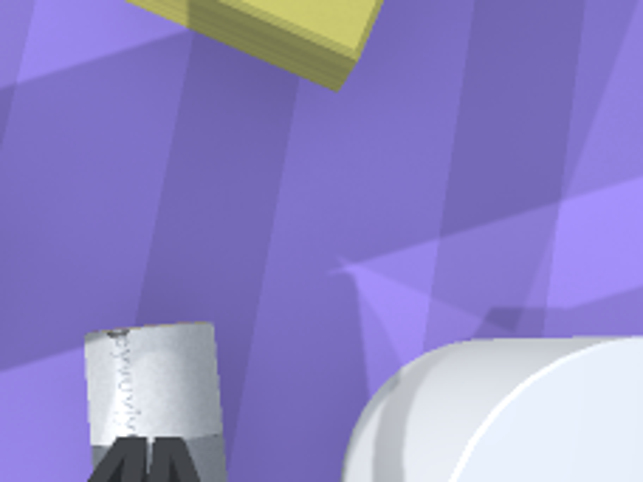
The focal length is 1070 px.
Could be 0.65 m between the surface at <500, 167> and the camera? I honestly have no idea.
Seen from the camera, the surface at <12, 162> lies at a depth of 0.184 m.
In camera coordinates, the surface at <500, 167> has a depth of 0.195 m.
